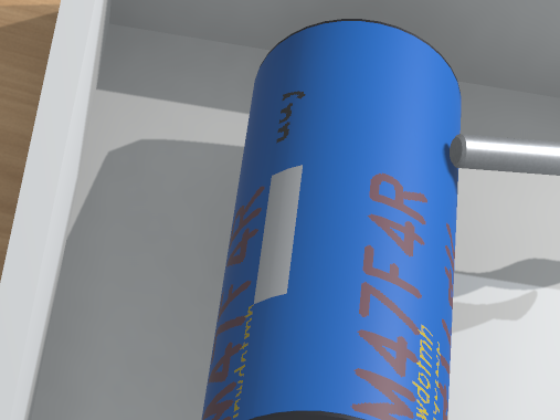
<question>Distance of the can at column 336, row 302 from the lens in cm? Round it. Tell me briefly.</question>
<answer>Roughly 44 centimetres from the viewpoint.</answer>
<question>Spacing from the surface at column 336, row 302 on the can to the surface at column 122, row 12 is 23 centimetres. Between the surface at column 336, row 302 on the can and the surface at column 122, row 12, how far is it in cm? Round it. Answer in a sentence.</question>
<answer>I get 23 centimetres.</answer>
